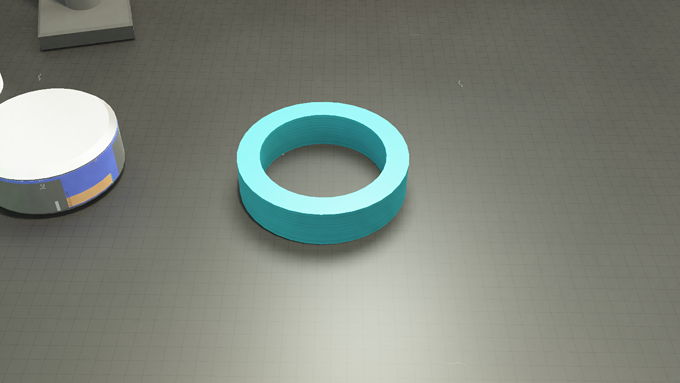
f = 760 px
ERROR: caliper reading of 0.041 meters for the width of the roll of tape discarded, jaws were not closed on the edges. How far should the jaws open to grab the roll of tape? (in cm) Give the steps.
Depth: about 44.1 cm
Edges: (238, 173), (407, 173)
Apparent size = 407 - 238 = 169 px
Physical size = depth * apparent size / focal length = 44.1 * 169 / 760 = 9.8 cm
